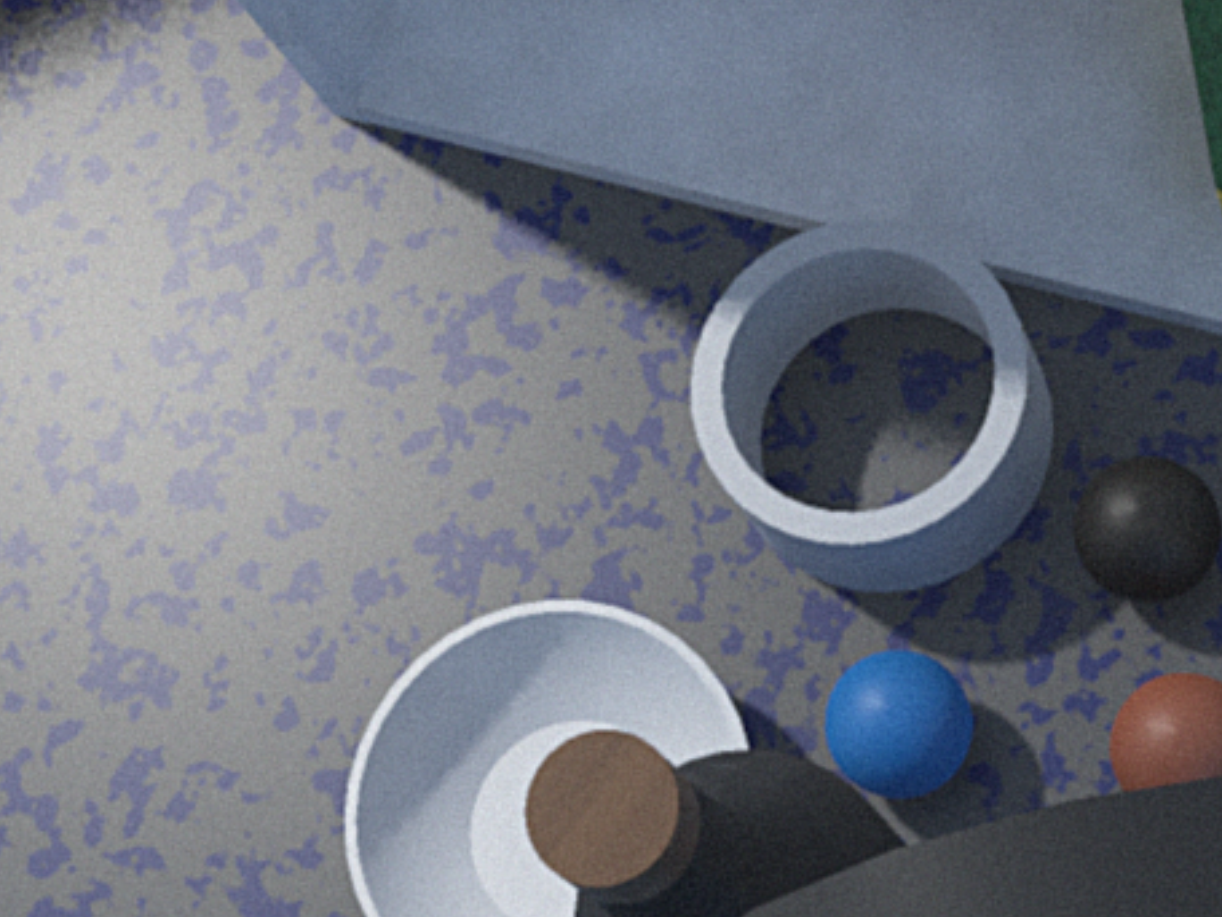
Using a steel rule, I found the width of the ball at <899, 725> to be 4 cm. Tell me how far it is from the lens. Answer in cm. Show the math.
True size = 4.0 cm (as stated)
Opposite edges: (826, 723), (971, 723)
Size in pixels = 971 - 826 = 145 px
Focal length: about 3480 px
Distance from the camera = focal length * true size / size in pixels = 3480 * 4.0 / 145 = 96.0 cm
